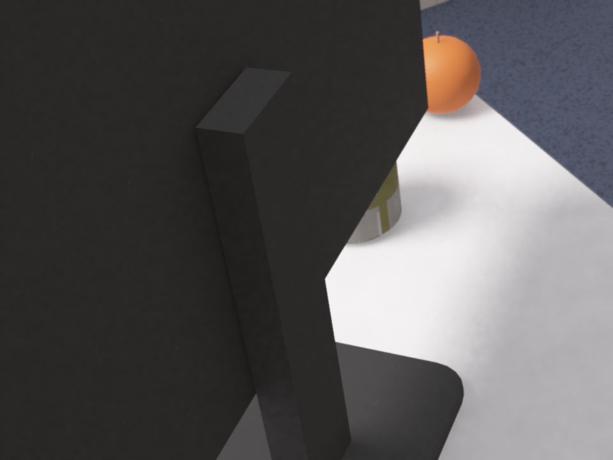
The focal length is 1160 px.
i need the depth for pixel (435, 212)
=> 92.5 centimetres
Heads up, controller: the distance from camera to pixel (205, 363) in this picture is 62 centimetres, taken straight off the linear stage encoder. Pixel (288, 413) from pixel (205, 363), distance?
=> 8.4 centimetres
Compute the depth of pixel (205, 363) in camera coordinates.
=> 62 centimetres
